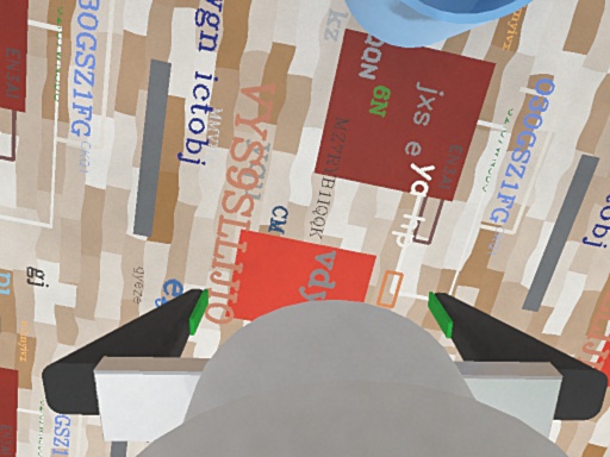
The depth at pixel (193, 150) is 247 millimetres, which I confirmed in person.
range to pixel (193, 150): 247 millimetres
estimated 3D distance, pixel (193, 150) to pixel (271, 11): 84 millimetres
